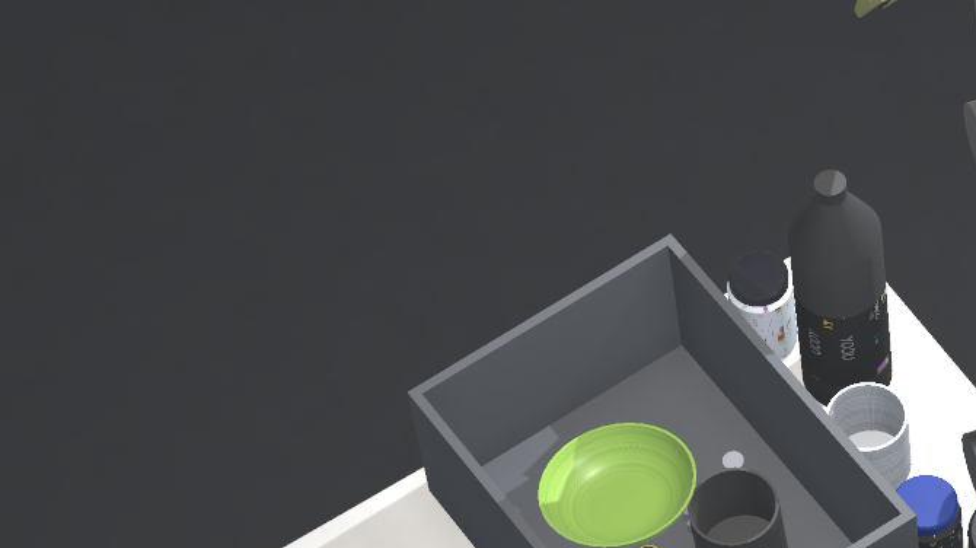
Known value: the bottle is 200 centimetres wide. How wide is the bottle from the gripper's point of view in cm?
Roughly 8 centimetres. The 200 centimetres figure must have the wrong number or unit.

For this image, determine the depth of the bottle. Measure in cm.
Approx. 470 centimetres

